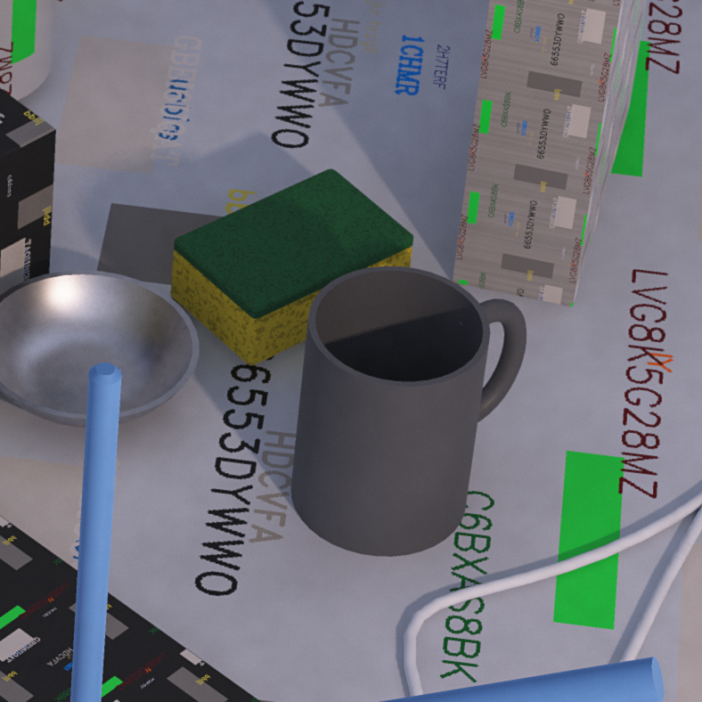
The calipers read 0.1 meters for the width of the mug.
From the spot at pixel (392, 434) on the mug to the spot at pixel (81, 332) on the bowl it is 0.25 meters.
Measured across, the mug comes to 0.1 meters.
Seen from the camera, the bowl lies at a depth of 2.37 meters.
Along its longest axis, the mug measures 0.16 meters.
